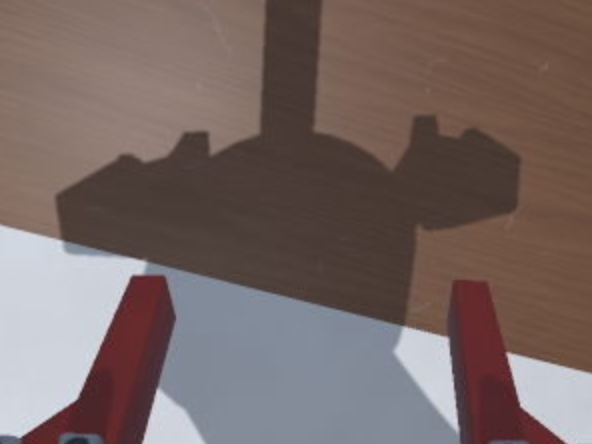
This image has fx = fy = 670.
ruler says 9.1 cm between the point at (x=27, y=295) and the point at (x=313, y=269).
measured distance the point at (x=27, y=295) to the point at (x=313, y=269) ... 9.1 cm
